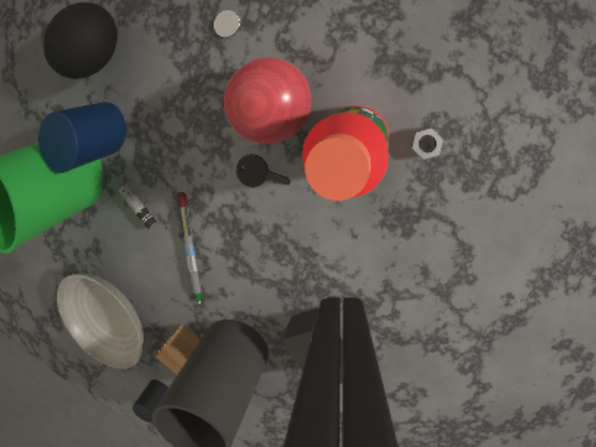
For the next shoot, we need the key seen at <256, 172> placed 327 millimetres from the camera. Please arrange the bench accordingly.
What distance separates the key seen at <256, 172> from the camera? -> Maybe 293 millimetres.
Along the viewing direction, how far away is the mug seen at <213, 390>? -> Depth: 273 millimetres.
